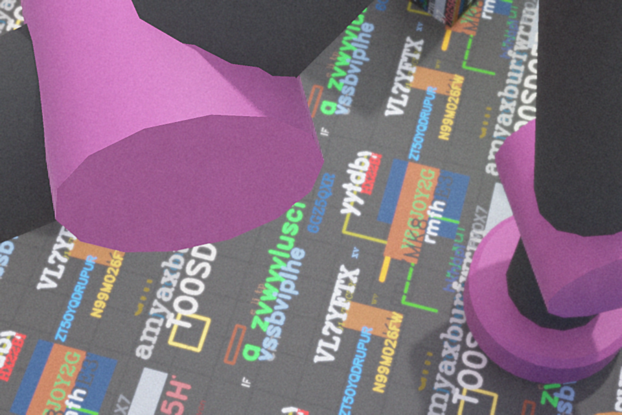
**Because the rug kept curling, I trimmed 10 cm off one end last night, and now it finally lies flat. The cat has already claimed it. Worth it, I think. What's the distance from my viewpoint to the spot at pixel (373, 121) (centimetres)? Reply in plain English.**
Maybe 69.3 cm.

